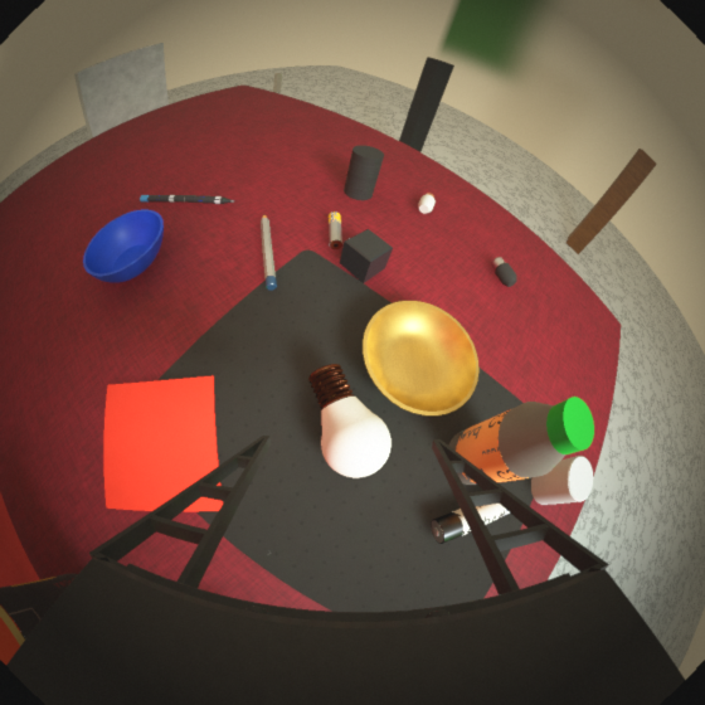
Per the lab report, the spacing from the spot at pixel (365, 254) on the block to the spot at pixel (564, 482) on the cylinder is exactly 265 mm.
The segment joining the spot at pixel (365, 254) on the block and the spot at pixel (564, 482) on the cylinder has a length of 265 mm.
